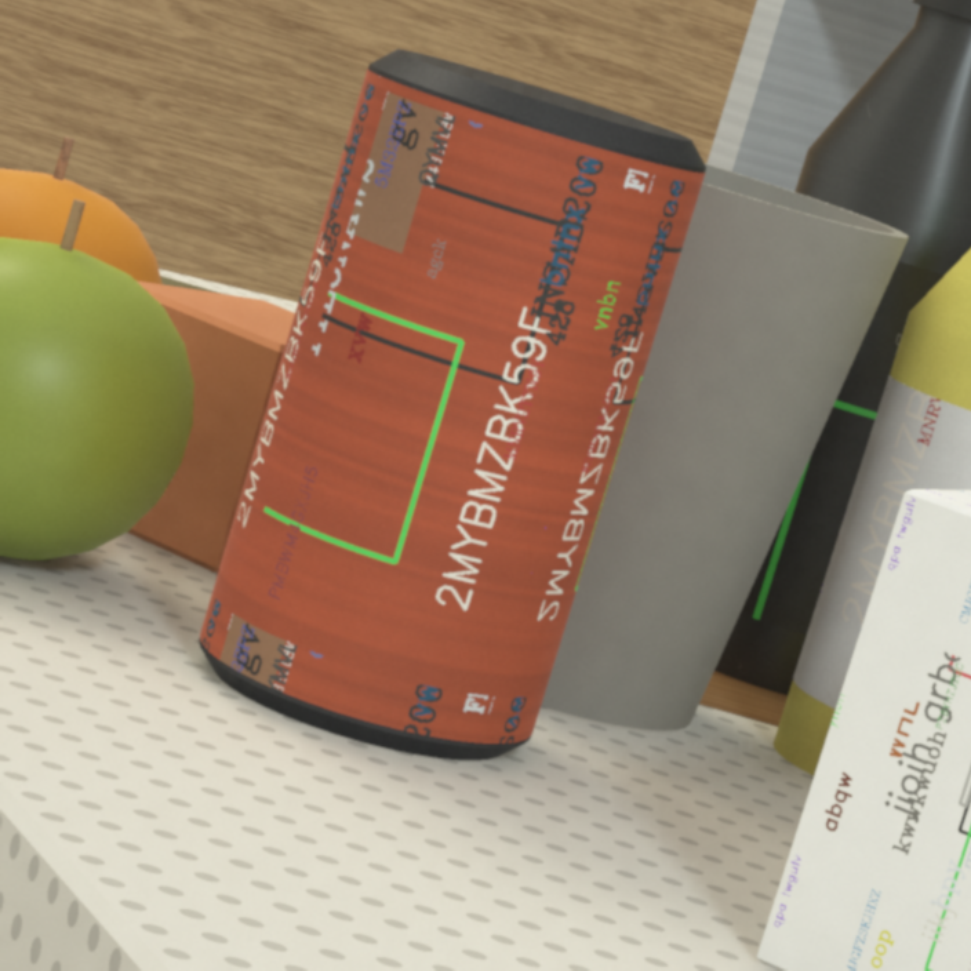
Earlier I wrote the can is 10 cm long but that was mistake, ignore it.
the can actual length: 12 cm.
